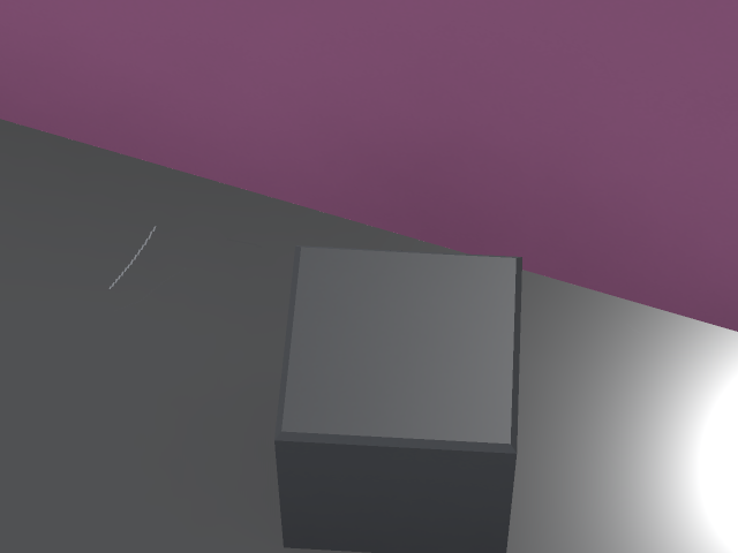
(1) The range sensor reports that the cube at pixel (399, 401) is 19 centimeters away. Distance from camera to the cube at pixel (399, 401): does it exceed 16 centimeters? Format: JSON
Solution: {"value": true}
